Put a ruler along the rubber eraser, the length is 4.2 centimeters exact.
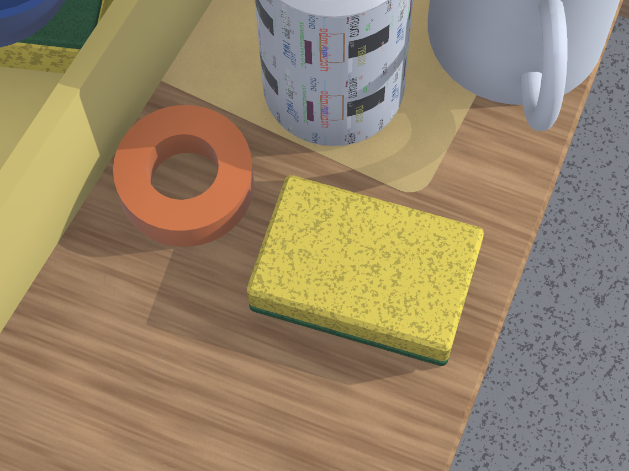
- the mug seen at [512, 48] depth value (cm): 62.7
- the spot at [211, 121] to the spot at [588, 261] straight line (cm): 93.9
